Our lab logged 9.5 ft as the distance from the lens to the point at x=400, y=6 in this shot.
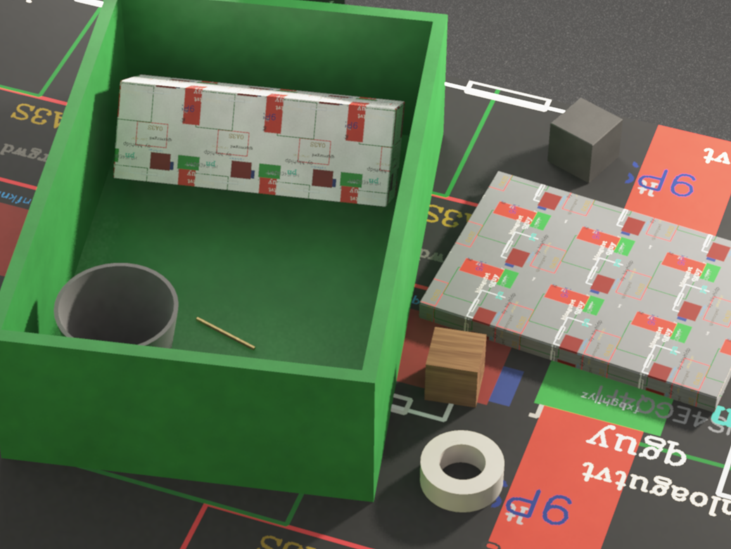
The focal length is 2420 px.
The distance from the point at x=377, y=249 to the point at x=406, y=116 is 0.4 ft.
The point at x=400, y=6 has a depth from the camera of 9.5 ft.
